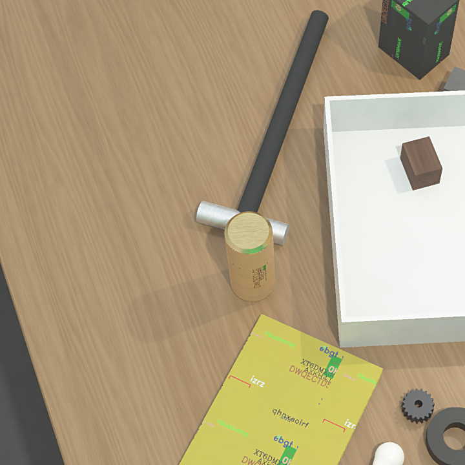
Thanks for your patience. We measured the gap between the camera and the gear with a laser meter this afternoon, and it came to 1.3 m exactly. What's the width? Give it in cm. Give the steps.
Depth: about 130.0 cm, as given
Edge pixels: (401, 403), (433, 408)
Apparent size = sqrt((433 - 401)^2 + (408 - 403)^2) = 32 px
Focal length: about 1160 px
True size = depth * apparent size / focal length = 130.0 * 32 / 1160 = 3.6 cm
